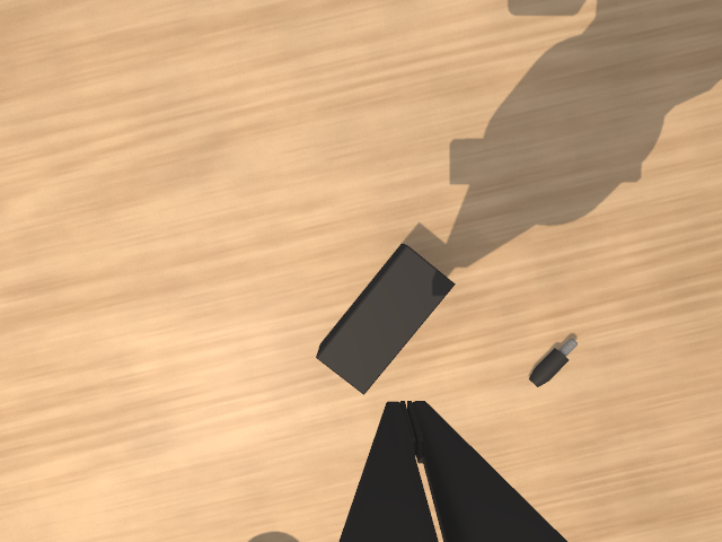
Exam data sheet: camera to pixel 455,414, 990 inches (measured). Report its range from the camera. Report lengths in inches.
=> It looks closer to 10.5 inches, so I'd double-check that 990 inches.
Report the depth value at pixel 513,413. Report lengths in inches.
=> Looks like 10.5 inches.
